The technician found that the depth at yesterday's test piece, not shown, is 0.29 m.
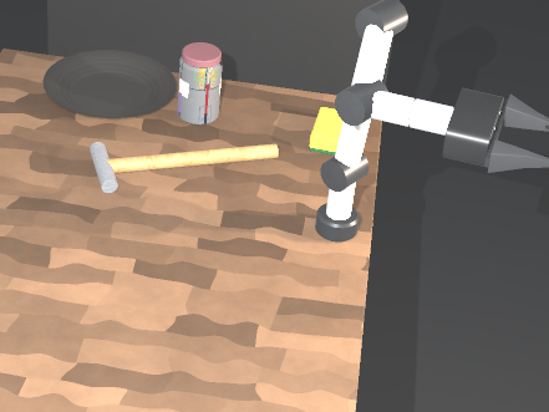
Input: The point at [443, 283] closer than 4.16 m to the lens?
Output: yes
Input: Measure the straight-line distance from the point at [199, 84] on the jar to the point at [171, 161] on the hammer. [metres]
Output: 0.16
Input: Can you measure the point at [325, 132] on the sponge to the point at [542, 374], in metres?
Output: 1.25
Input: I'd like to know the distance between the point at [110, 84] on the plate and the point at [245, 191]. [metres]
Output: 0.39
